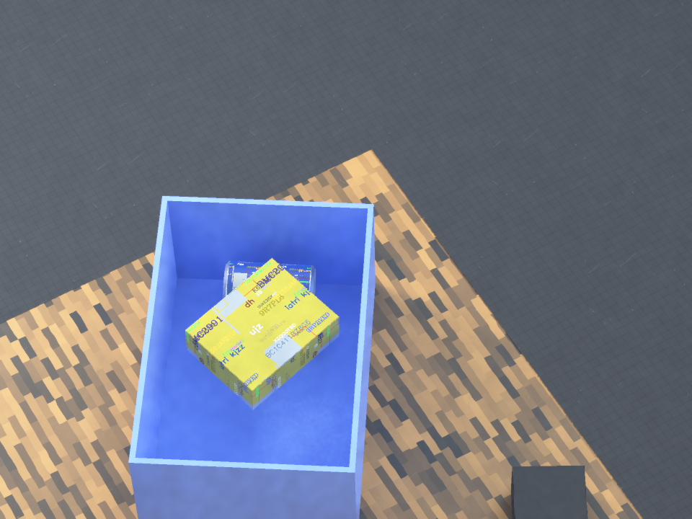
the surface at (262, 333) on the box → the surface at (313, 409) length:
0.18 meters
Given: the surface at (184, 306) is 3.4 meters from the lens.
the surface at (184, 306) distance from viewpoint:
3.4 meters
